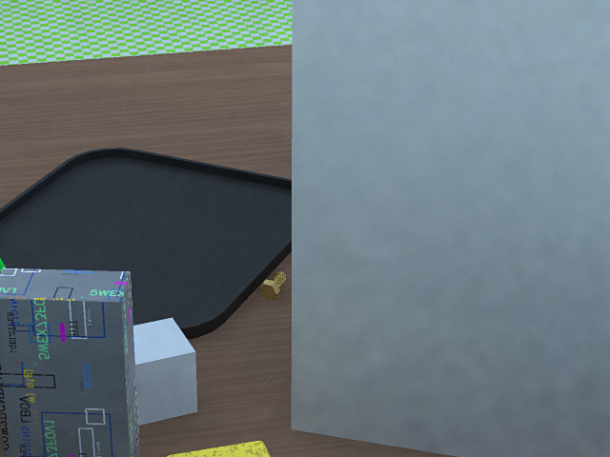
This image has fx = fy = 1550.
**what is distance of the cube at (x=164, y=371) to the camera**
Close to 1162 mm.

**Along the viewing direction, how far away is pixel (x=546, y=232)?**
About 1041 mm.

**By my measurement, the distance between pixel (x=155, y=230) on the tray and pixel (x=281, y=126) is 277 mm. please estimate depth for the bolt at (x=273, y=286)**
It's 1338 mm away.

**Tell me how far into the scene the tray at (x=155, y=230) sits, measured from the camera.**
The depth is 1452 mm.

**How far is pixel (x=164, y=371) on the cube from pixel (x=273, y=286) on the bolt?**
Straight line: 199 mm.

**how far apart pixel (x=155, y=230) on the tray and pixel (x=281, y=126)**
The stated value is 277 mm.

